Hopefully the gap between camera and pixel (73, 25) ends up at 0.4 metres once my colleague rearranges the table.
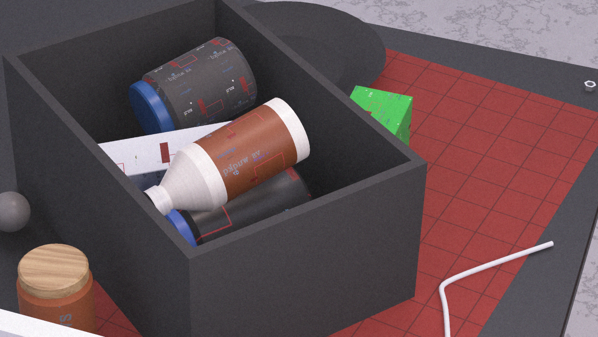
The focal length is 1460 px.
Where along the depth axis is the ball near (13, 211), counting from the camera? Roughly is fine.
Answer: 1.5 metres
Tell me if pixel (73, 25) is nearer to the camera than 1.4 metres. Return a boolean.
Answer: false
